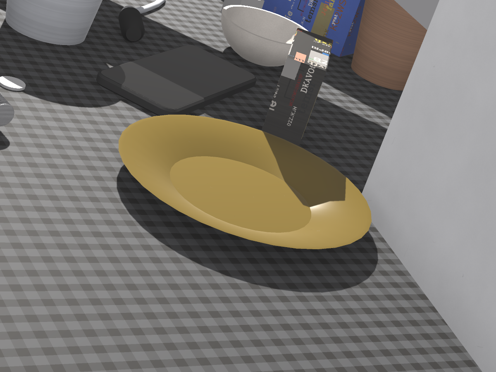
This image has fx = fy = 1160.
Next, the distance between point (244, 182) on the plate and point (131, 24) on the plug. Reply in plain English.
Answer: Close to 0.229 metres.
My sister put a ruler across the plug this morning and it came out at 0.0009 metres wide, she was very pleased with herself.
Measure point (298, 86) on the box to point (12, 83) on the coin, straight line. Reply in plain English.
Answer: I get 0.195 metres.
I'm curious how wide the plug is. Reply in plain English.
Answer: I think there's been a mix-up: it looks like 0.018 metres, not 0.0009 metres.
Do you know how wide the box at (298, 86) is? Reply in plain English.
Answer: 0.028 metres wide.
